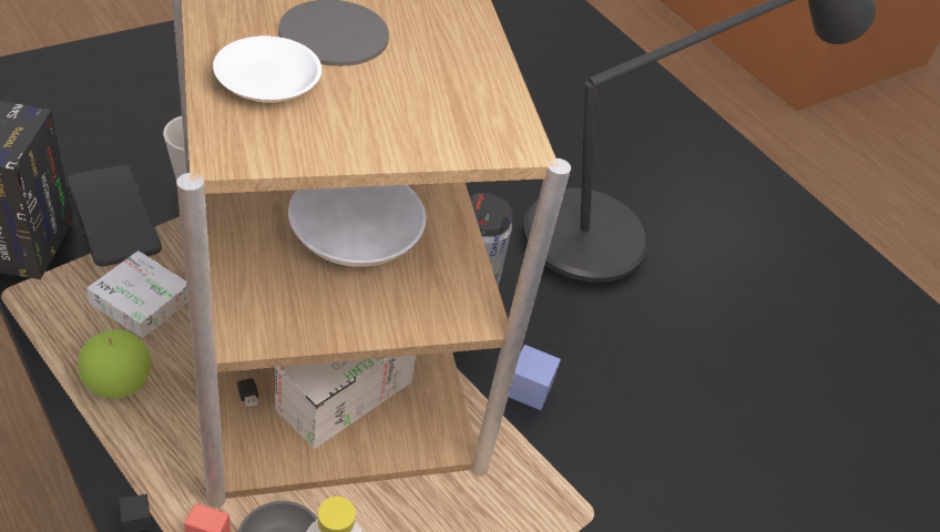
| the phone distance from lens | 47.1 in. |
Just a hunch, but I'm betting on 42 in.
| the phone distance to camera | 47.1 in. |
